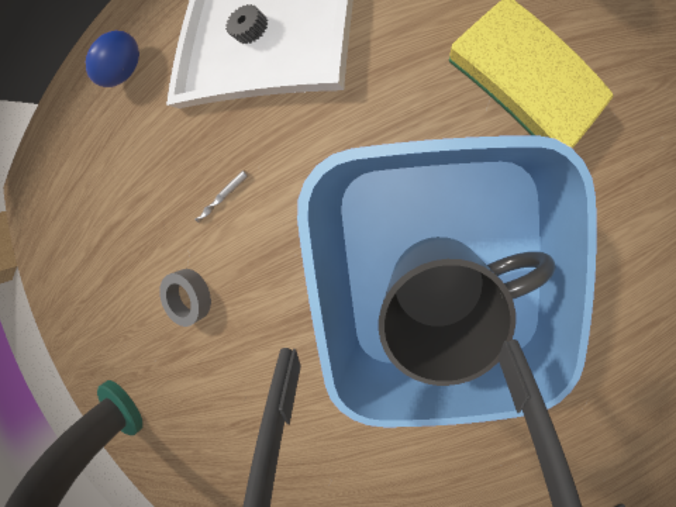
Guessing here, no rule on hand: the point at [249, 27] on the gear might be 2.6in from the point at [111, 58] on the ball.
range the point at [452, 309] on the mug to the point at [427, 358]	2.2in
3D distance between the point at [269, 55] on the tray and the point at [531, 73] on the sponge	7.7in
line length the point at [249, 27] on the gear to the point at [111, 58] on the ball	6in
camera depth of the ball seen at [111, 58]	8.1in
